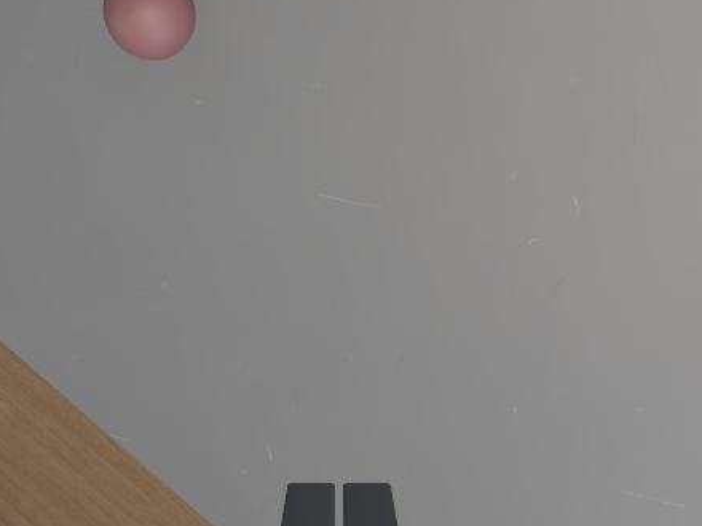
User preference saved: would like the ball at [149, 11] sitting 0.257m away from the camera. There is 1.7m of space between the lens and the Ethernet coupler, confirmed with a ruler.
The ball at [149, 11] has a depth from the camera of 0.296m.
